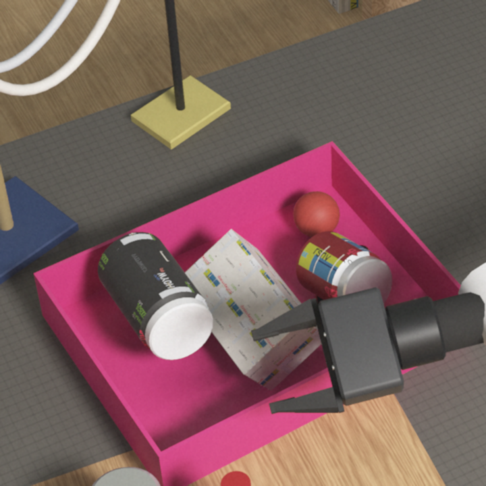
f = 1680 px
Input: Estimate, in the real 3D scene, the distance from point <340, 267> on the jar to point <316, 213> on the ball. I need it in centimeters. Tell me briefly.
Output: About 14 centimetres.
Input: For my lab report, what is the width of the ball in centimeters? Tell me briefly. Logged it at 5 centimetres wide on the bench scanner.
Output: 5 centimetres, going by the figure you gave.
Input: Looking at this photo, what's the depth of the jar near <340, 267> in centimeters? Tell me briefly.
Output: 175 centimetres from the camera.
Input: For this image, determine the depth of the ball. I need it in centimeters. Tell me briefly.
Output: Depth: 186 centimetres.
